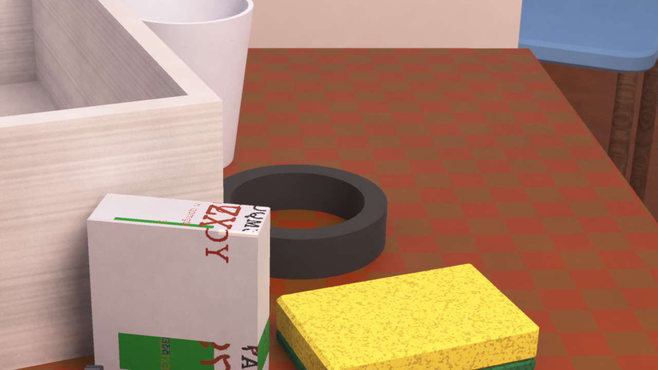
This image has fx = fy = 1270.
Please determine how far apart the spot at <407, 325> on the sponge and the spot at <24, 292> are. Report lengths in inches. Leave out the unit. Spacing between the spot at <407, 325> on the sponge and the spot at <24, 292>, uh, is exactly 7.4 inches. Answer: 7.4
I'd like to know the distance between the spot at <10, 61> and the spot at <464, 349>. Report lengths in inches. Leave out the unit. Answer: 20.6
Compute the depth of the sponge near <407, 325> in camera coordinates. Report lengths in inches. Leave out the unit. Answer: 24.7
